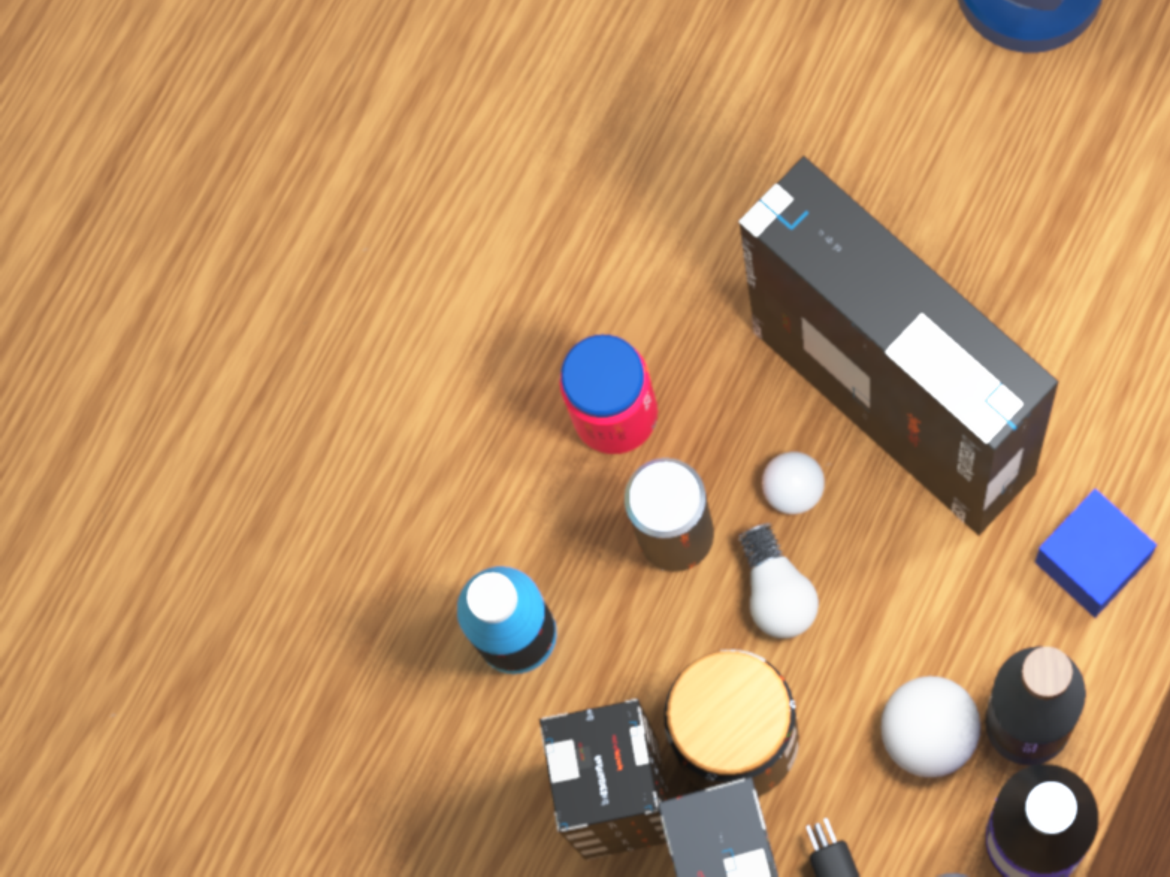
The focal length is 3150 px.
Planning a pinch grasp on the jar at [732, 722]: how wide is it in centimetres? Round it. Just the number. 9
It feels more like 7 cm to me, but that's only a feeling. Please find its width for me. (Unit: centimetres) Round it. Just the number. 9
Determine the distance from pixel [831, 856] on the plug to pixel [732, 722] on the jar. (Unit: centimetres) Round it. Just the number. 14
